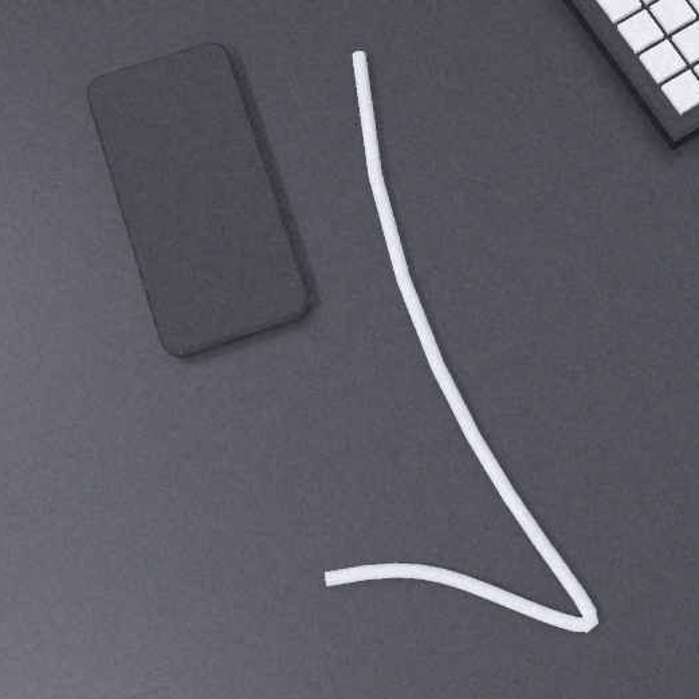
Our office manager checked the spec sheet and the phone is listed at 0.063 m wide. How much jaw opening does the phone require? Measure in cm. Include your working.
Actual size ≈ 6.3 cm (as stated)
There's nothing to calculate: the width is 6.3 cm.
